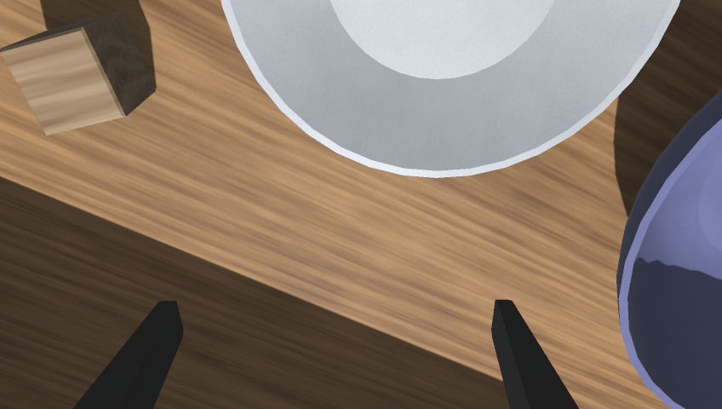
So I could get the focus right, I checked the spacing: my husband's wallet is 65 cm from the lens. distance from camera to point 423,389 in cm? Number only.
30
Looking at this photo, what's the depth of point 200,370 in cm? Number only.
29
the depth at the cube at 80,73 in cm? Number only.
18
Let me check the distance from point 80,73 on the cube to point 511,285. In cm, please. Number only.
20
